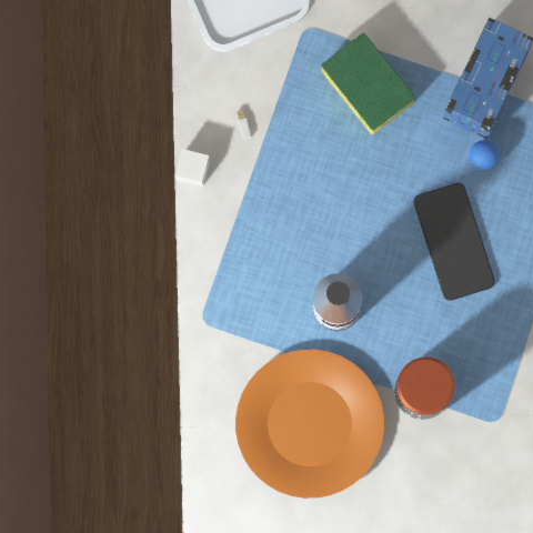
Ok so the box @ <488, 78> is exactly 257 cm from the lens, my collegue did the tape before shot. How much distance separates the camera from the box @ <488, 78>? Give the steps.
Depth = 257.0 cm (as stated)
No estimate is needed, so the answer is 257.0 cm.
